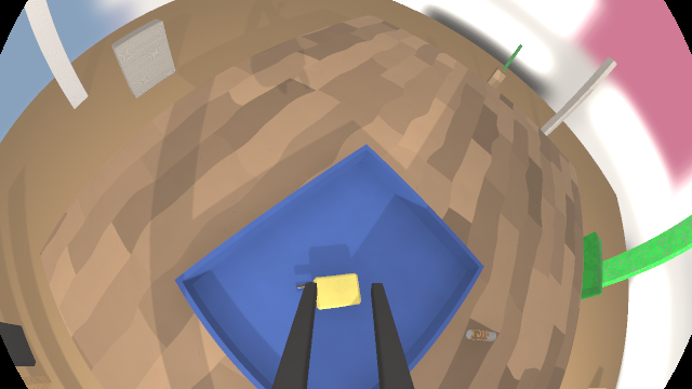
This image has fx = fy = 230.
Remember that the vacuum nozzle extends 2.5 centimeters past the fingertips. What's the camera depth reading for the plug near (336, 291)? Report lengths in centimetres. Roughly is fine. Close to 23 centimeters.
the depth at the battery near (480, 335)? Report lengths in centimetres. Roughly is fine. The depth is 23 centimeters.
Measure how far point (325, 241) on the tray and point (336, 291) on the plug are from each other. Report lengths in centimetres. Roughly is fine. Roughly 6 centimeters in a straight line.
